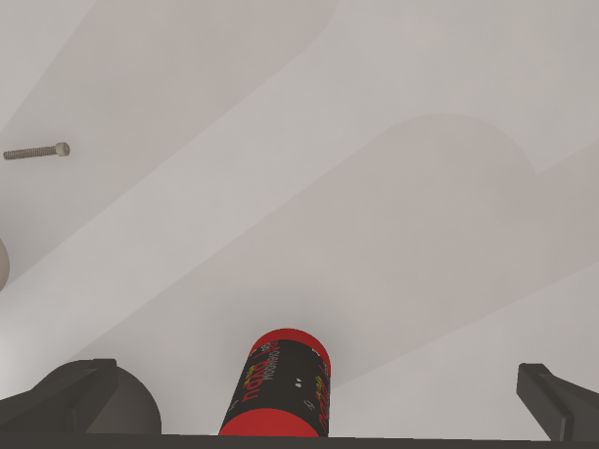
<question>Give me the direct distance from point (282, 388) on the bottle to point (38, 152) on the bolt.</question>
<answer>18.6 cm</answer>
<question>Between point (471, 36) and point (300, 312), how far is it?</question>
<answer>17.4 cm</answer>
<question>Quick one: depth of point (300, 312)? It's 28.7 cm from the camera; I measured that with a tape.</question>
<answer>28.7 cm</answer>
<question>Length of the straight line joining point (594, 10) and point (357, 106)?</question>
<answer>12.2 cm</answer>
